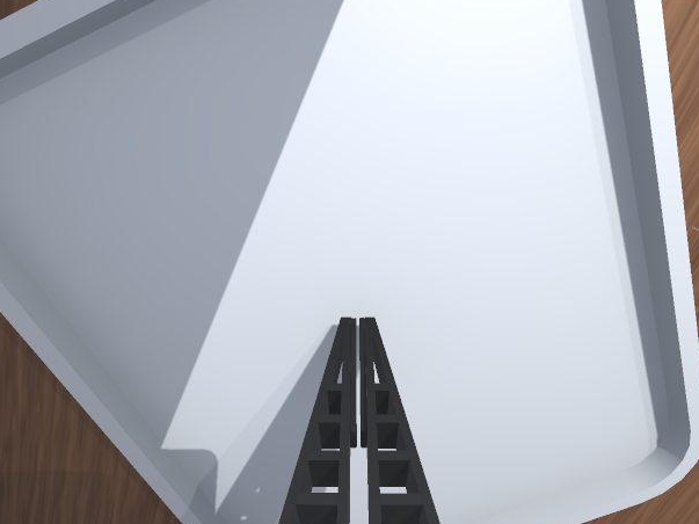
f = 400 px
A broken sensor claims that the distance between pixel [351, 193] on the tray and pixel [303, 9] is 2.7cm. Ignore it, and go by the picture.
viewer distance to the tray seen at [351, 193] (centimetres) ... 12.3
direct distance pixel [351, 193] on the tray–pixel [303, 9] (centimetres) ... 5
